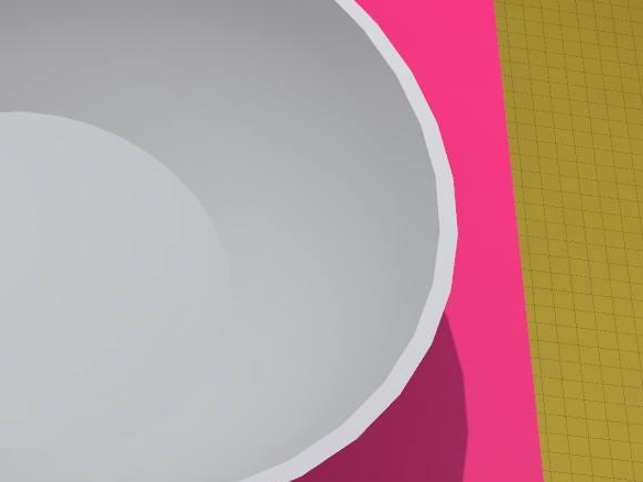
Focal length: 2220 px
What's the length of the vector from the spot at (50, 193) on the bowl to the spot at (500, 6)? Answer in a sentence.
The direct distance between the spot at (50, 193) on the bowl and the spot at (500, 6) works out to 0.634 m.
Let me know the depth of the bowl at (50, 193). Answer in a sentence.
Measured from the camera, the bowl at (50, 193) is 0.382 m away.
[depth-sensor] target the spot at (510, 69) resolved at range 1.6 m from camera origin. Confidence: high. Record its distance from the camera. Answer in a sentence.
The depth of the spot at (510, 69) is 1.6 m.
